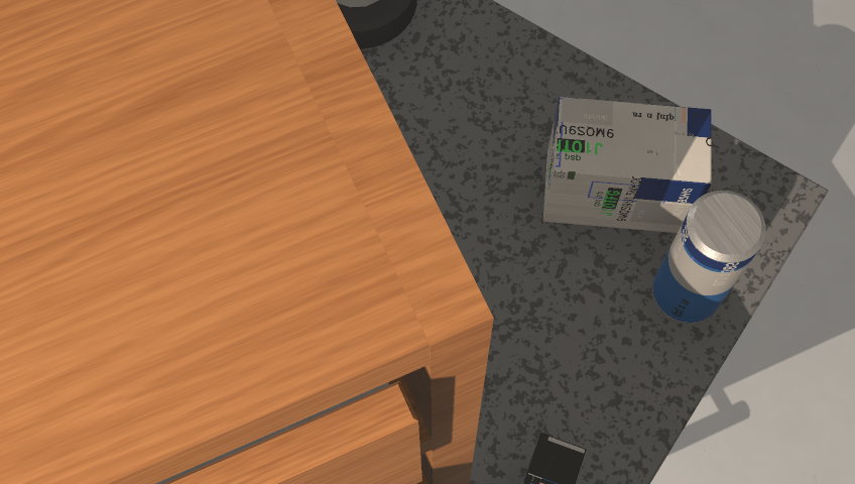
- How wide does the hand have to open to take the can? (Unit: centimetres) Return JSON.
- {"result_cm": 5.1}
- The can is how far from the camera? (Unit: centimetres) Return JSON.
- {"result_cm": 73.6}
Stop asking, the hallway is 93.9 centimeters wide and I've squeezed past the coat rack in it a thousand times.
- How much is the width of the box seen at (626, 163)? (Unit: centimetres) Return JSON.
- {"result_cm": 11.9}
